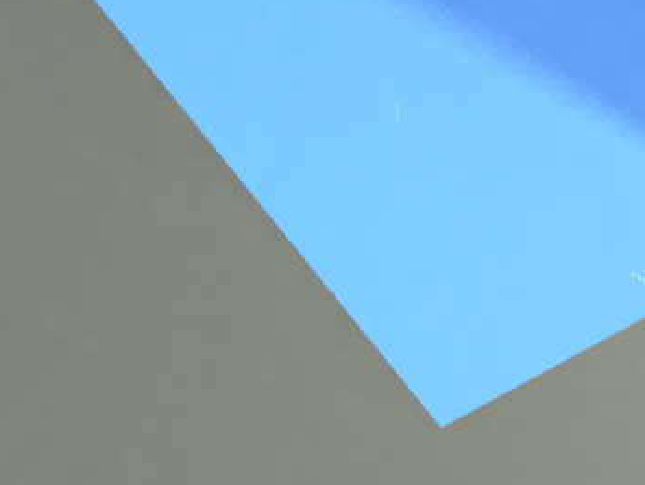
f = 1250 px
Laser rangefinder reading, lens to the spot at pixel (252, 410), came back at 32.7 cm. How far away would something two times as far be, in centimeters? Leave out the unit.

65.4

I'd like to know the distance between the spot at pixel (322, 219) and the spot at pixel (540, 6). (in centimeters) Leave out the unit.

7.1

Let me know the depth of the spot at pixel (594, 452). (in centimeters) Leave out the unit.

31.8

